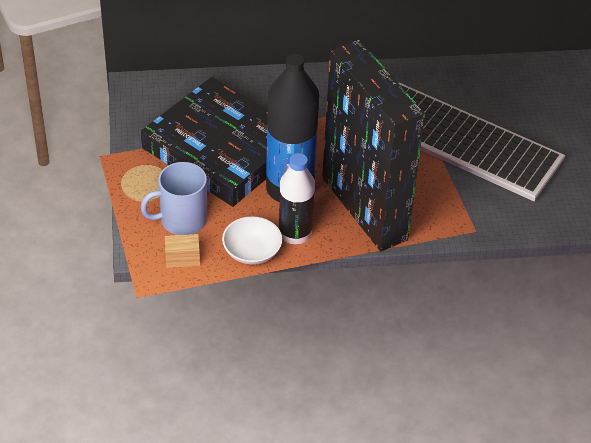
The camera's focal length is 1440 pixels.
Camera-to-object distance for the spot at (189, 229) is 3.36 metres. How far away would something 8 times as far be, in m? 26.88 metres.
